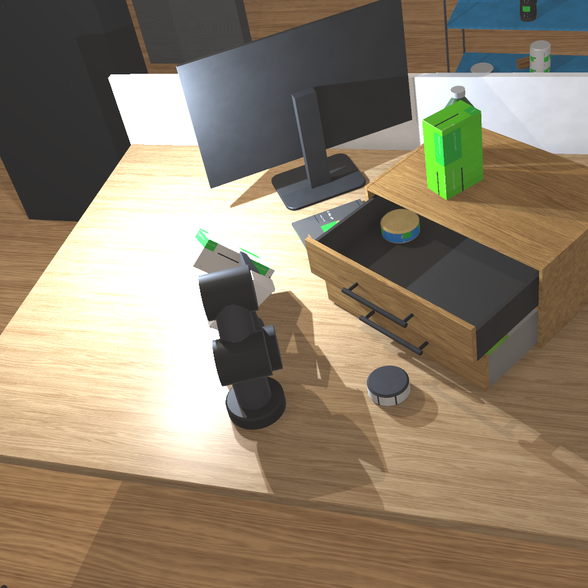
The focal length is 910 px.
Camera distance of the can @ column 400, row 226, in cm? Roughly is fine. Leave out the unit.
199
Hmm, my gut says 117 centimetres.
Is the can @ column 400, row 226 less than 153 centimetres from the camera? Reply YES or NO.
NO
